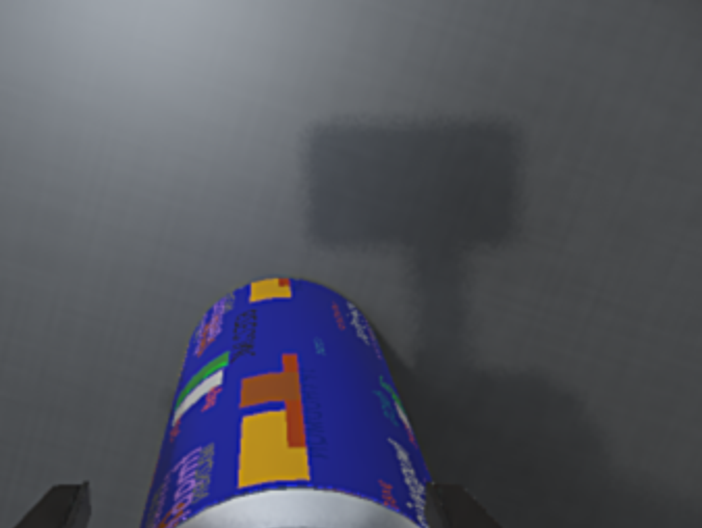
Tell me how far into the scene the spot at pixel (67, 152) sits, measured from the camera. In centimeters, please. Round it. 21
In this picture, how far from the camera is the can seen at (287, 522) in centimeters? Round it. 12
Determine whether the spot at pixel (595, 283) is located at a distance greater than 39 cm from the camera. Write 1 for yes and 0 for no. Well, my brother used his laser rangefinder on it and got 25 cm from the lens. 0
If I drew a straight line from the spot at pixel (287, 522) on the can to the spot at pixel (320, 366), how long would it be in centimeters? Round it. 5
